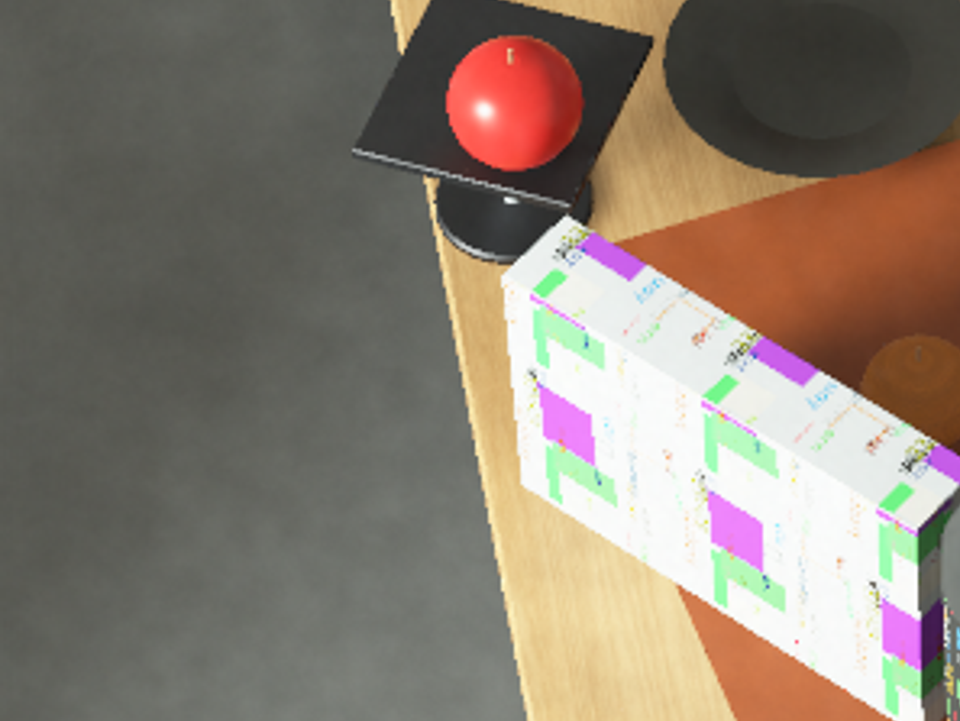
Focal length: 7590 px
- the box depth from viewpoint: 4.08 m
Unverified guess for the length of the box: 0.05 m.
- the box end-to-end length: 0.29 m
